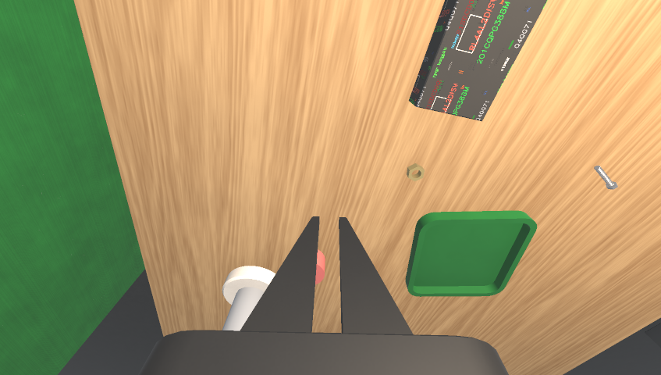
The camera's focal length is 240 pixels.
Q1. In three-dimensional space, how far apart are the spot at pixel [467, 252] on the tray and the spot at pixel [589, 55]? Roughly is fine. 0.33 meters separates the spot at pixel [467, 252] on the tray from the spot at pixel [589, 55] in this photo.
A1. 0.33 meters

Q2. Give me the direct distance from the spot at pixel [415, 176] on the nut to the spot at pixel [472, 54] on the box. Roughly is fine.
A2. approx. 0.17 meters

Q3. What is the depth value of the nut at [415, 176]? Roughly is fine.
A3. approx. 0.37 meters

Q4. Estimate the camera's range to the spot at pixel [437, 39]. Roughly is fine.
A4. approx. 0.26 meters

